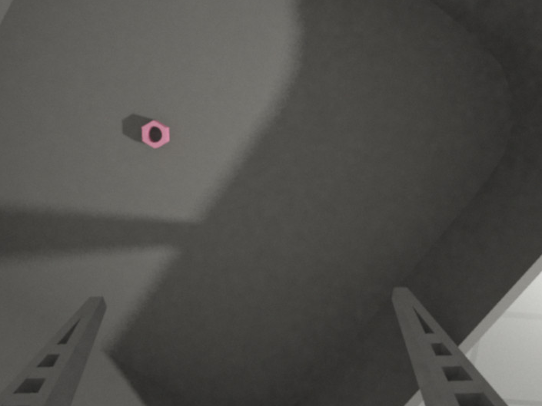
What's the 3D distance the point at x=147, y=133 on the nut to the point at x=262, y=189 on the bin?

53 millimeters.

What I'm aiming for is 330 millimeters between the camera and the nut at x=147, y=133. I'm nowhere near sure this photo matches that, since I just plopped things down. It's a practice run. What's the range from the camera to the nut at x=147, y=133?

159 millimeters.

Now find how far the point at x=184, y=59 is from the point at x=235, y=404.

162 millimeters.

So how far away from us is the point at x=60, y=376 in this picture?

112 millimeters.

